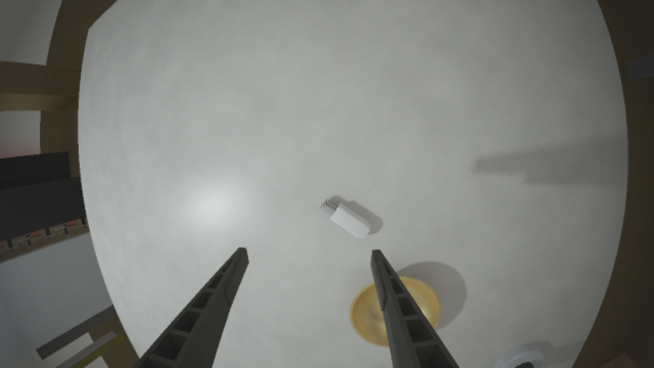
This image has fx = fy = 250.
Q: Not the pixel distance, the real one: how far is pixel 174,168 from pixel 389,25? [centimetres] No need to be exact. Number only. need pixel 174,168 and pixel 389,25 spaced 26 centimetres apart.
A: 33
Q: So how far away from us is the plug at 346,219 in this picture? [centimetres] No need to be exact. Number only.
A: 25
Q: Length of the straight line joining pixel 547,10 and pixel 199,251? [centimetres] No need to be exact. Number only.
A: 58
